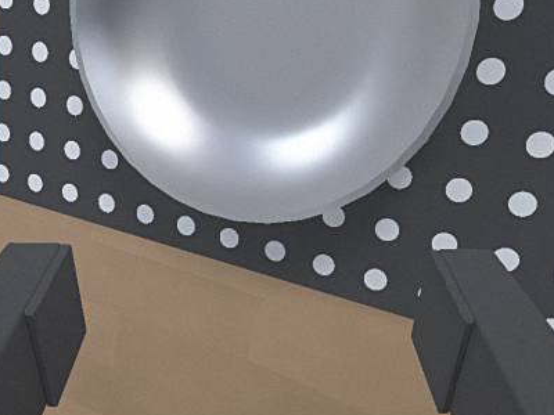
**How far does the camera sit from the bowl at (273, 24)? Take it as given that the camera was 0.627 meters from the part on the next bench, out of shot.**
Roughly 0.214 meters.

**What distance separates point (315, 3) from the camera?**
Roughly 0.207 meters.

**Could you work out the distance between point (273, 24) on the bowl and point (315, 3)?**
Roughly 0.019 meters.

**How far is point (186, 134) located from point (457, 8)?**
Roughly 0.117 meters.

